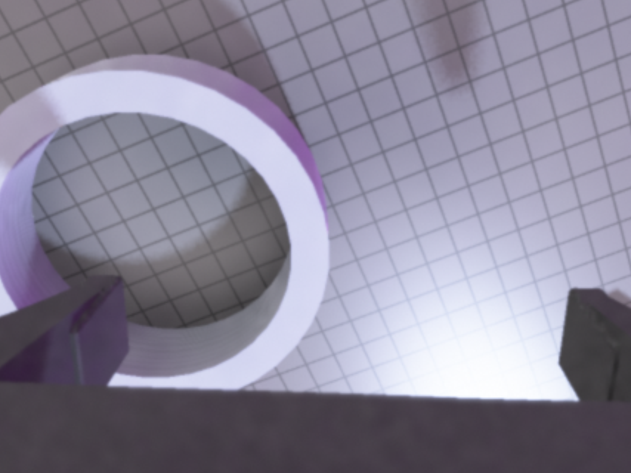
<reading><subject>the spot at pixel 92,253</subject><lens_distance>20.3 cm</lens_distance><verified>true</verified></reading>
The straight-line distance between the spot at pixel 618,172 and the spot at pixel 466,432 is 14.3 cm.
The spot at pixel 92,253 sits 20.3 cm from the camera.
